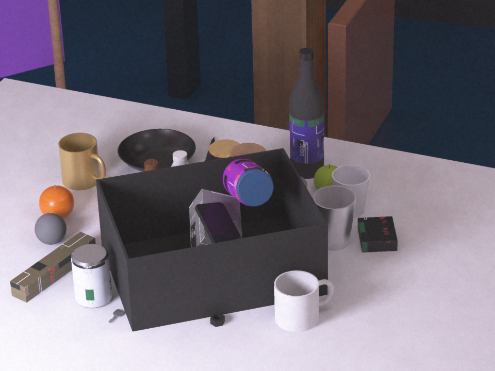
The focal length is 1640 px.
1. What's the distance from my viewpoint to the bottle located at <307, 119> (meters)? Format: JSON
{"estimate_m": 3.6}
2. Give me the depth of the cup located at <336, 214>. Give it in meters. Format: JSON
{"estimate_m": 3.3}
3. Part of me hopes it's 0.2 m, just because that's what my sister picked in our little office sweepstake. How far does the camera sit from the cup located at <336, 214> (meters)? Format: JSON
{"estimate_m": 3.3}
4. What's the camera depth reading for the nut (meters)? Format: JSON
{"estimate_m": 3.2}
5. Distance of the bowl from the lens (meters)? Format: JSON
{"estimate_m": 3.8}
